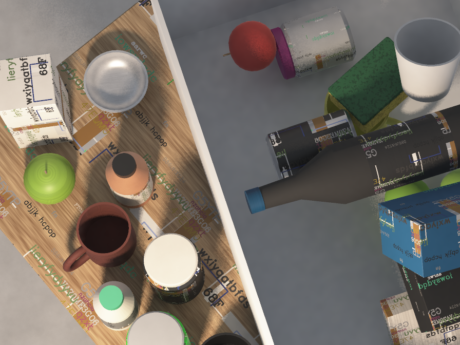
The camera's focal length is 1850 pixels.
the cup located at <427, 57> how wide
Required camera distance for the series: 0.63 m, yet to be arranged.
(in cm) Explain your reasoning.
Depth ≈ 229.5 cm
Edge pixels: (394, 48), (456, 69)
Size in the image = √((456 − 394)² + (69 − 48)²) = 65 px
True size = depth × size in the image / focal length = 229.5 × 65 / 1850 = 8.1 cm
